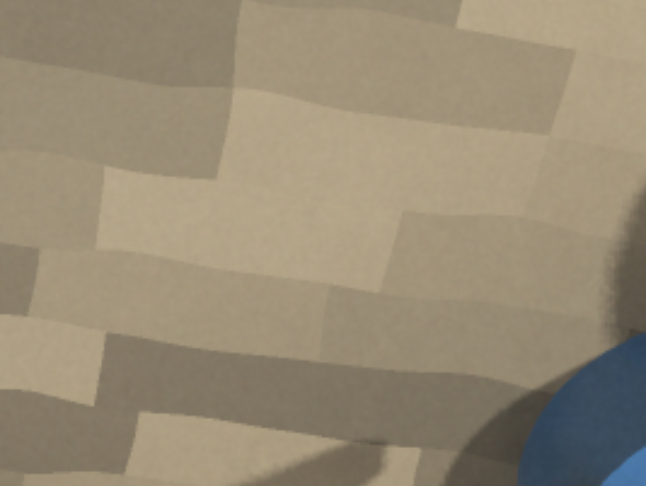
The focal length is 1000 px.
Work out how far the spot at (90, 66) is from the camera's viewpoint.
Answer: About 124 mm.
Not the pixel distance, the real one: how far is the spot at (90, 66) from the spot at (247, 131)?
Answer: ~22 mm
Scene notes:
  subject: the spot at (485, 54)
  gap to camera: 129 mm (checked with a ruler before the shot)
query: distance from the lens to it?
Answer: You said it's 129 mm.
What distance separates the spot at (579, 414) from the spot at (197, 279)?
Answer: It comes to 56 mm.
